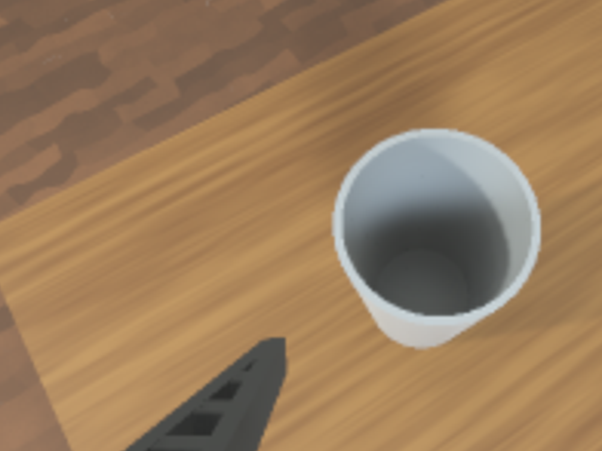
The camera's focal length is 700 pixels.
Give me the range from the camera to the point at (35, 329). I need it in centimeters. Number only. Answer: 36.5
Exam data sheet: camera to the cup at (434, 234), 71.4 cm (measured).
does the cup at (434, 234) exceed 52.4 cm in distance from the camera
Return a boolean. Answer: True
